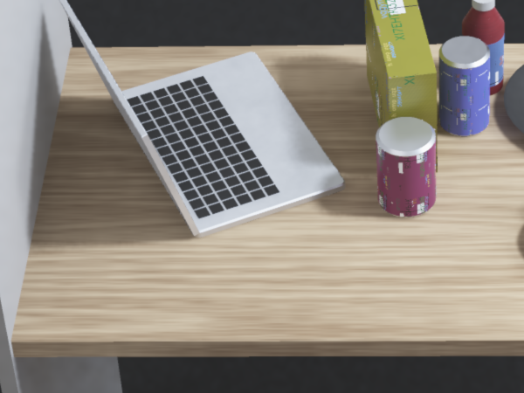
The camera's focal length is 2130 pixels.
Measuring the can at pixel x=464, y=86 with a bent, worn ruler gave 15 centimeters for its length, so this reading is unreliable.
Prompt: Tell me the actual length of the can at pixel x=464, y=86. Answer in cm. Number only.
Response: 13

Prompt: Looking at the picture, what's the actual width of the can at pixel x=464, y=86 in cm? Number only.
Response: 6

